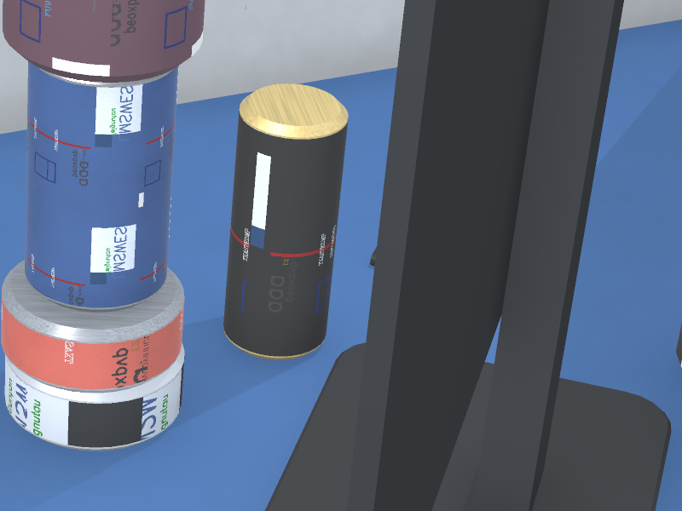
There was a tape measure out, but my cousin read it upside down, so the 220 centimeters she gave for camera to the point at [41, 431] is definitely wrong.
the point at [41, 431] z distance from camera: 100.1 centimeters
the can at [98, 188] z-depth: 94.1 centimeters
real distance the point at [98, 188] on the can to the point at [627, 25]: 62.9 centimeters
